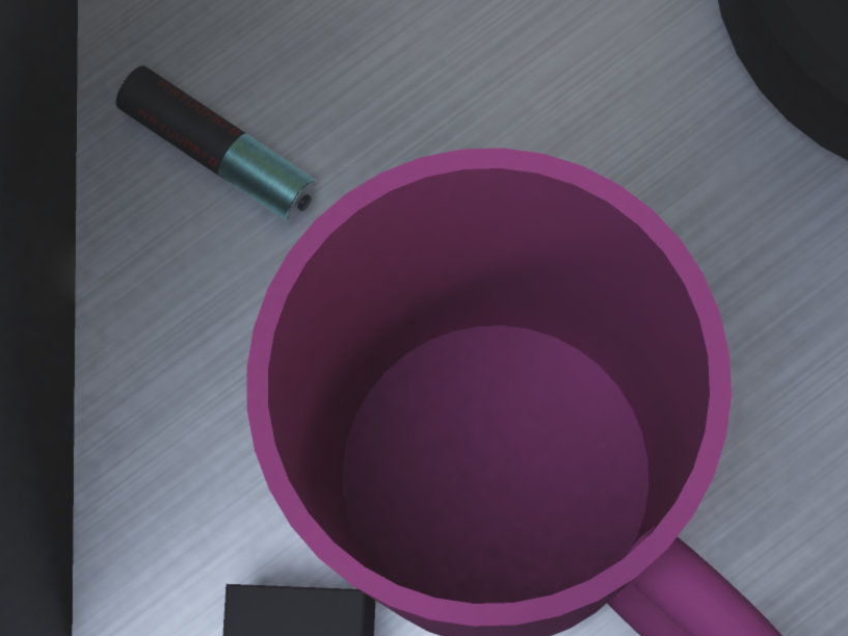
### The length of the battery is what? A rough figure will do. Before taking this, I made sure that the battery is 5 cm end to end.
5 cm

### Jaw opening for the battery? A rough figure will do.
about 1 cm

